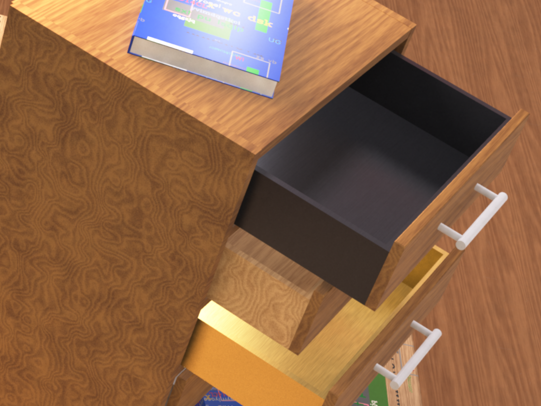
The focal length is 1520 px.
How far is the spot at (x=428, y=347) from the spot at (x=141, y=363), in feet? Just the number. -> 1.1
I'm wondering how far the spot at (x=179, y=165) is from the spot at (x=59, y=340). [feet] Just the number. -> 1
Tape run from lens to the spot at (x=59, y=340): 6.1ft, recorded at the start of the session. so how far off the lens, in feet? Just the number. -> 6.1
